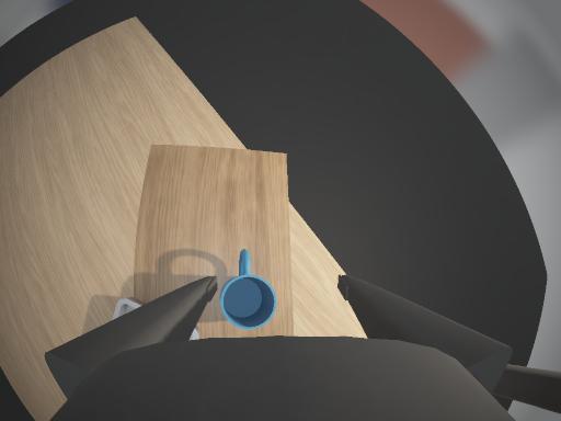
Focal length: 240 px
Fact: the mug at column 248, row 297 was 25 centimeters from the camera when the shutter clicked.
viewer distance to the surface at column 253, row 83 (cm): 117.4
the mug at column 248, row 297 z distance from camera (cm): 25
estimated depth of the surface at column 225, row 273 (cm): 25.4
